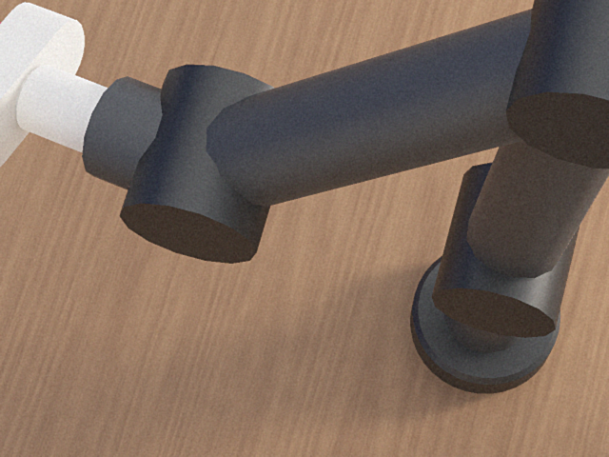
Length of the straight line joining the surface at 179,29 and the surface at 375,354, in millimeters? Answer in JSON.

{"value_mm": 316}

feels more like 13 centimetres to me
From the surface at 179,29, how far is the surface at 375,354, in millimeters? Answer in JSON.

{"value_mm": 316}

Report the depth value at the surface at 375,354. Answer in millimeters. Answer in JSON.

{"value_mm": 1368}

